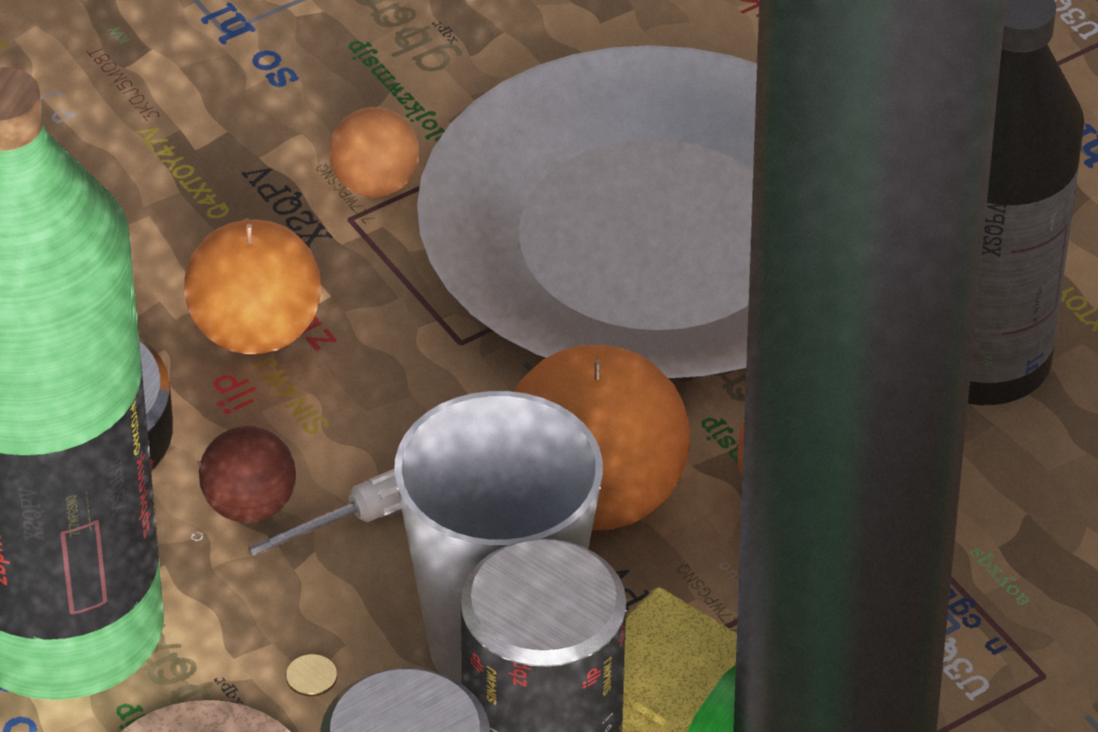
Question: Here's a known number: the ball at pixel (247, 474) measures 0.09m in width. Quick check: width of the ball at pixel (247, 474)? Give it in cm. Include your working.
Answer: Real size = 9.0 cm (your figure)
No estimate is needed, so the answer is 9.0 cm.
